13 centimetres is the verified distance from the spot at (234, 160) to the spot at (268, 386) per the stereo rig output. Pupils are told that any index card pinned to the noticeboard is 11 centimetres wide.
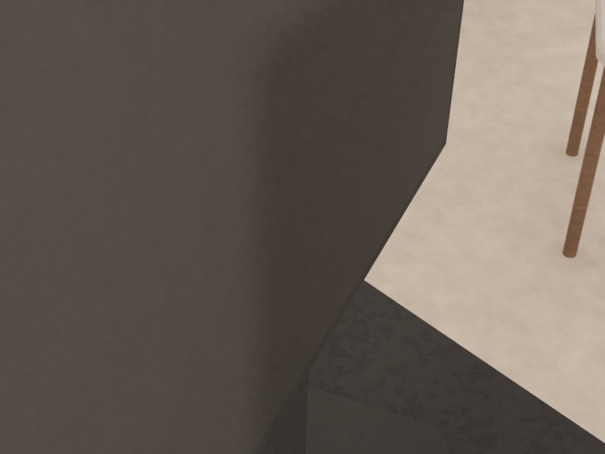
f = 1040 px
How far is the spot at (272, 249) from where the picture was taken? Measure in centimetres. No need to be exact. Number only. 39
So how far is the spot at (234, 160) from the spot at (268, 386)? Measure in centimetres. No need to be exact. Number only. 13
